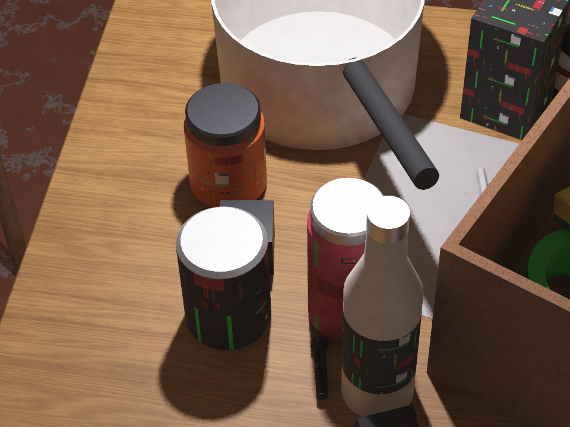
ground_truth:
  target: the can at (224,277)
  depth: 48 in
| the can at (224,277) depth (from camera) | 48 in |
